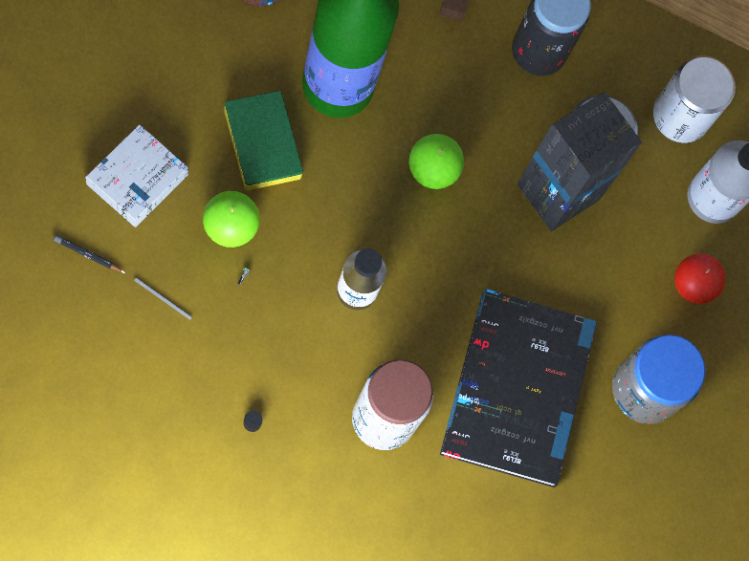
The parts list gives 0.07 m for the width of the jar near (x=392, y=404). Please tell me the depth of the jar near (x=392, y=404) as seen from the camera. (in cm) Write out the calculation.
Real size = 7.0 cm, as given
Edges: (365, 386), (420, 423)
Size in pixels = √((420 - 365)² + (423 - 386)²) = 66 px
Focal length ≈ 1840 px
Depth = focal length · real size / size in pixels = 1840 · 7.0 / 66 = 195.2 cm
